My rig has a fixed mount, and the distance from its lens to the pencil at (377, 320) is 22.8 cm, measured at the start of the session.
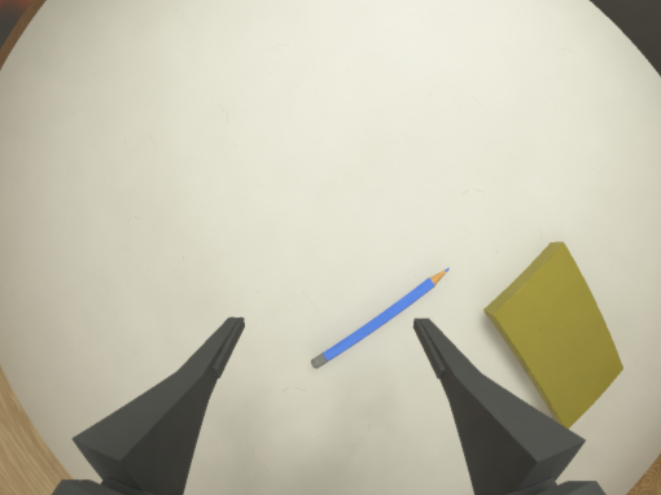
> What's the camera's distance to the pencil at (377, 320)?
Based on your figure, 22.8 cm.
